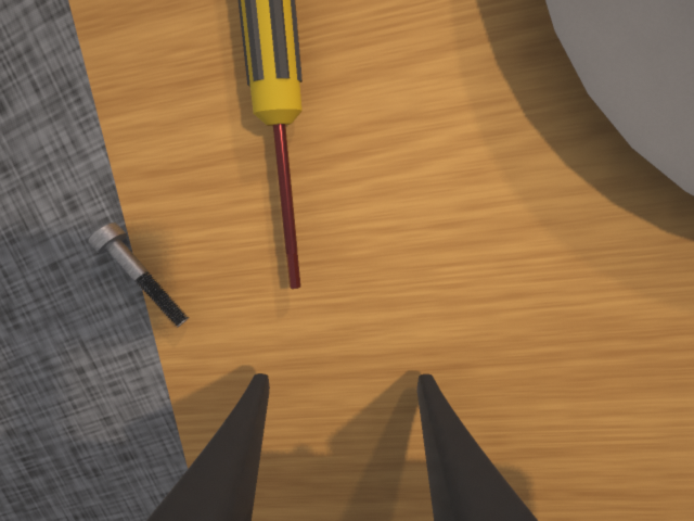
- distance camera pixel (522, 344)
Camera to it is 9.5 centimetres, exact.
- It's 9.5 centimetres.
